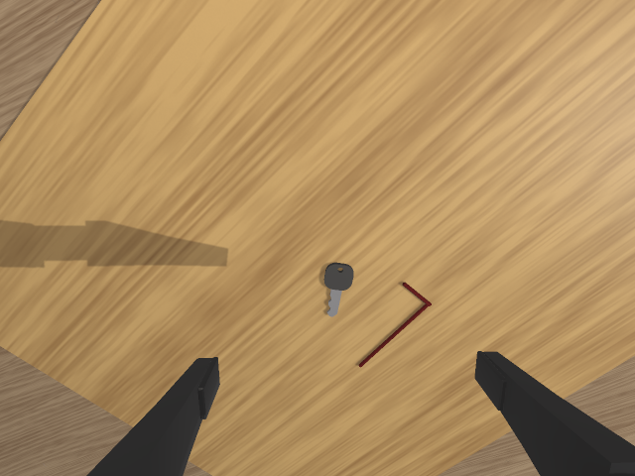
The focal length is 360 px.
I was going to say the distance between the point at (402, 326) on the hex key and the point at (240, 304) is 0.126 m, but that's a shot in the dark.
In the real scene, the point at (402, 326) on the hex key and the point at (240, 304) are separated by 0.123 m, point to point.
